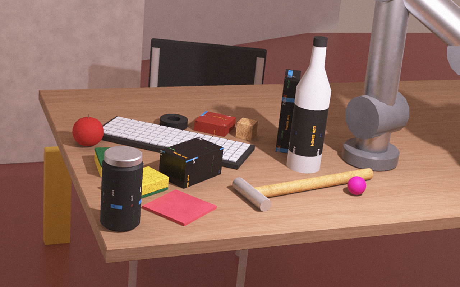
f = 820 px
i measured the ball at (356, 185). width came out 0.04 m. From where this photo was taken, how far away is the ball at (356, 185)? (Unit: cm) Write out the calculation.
Physical size = 4.0 cm (your figure)
Edges: (347, 185), (366, 185)
Size in pixels = 366 - 347 = 19 px
Depth = focal length × physical size / size in pixels = 820 × 4.0 / 19 = 172.6 cm
